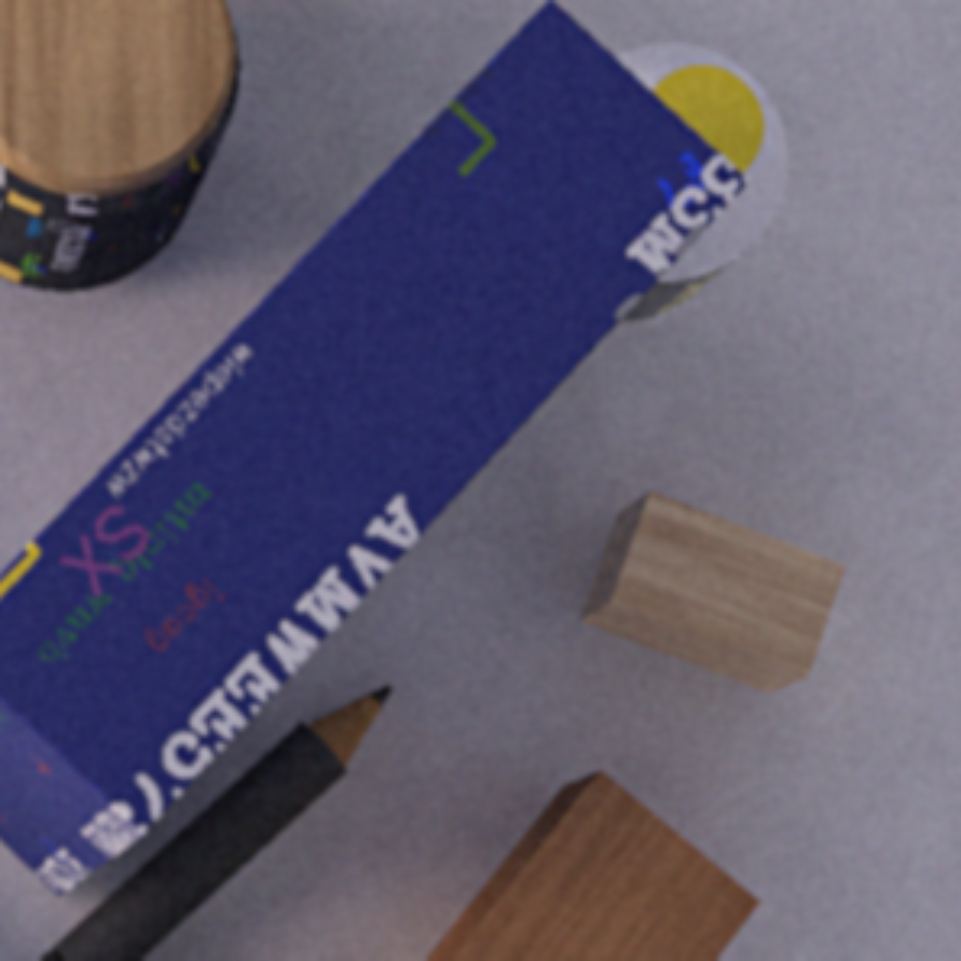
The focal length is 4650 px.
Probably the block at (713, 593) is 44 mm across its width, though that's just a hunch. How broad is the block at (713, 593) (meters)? I'd say 0.058 meters.
